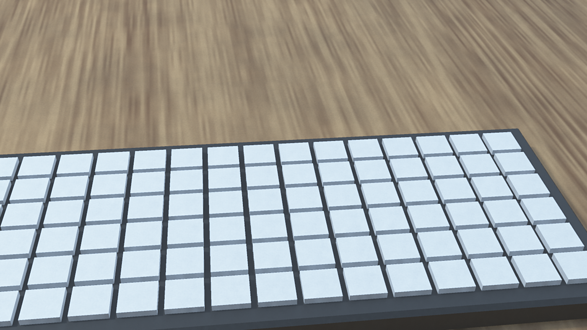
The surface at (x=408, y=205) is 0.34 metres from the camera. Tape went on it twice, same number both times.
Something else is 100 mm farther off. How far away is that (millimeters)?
440
